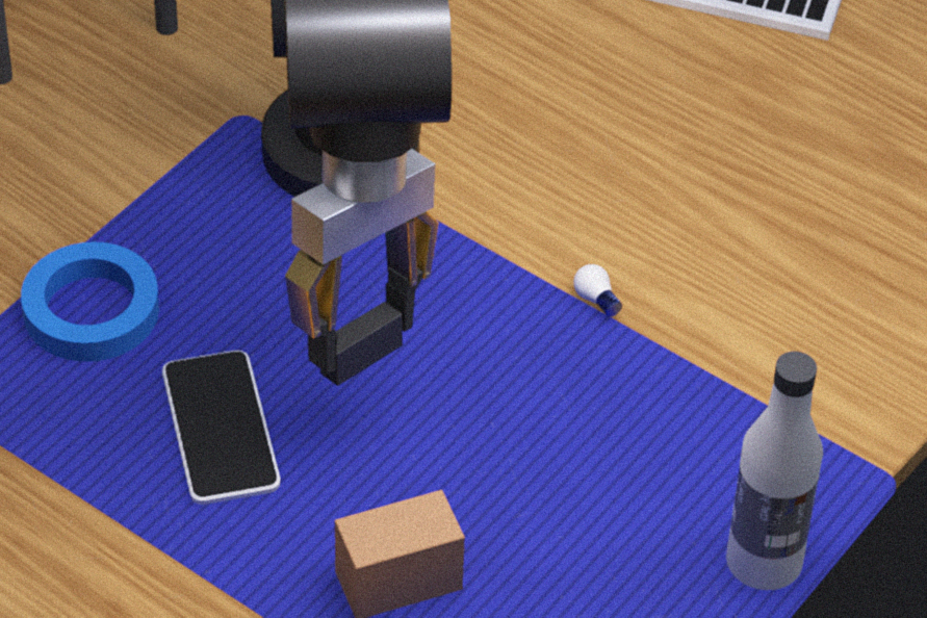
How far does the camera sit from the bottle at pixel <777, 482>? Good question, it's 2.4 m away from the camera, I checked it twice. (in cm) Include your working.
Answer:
Depth ≈ 240.0 cm (as stated)
Answer: 240.0 cm
